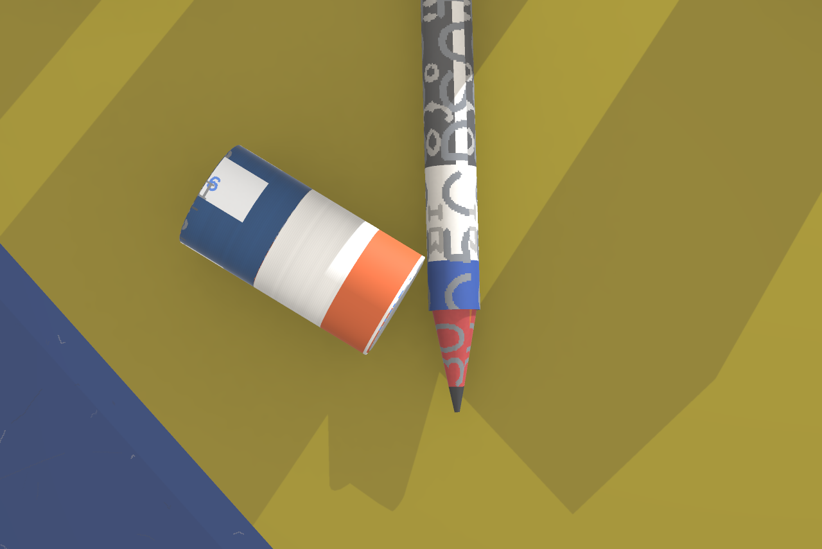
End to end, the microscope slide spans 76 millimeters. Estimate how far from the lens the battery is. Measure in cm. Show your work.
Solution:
True span: about 5.0 cm
Edge pixels: (202, 188), (397, 307)
Span in the image = sqrt((397 - 202)^2 + (307 - 188)^2) = 228 px
Focal length: about 1500 px
Distance from the camera = focal length * true span / span in the image = 1500 * 5.0 / 228 = 32.9 cm
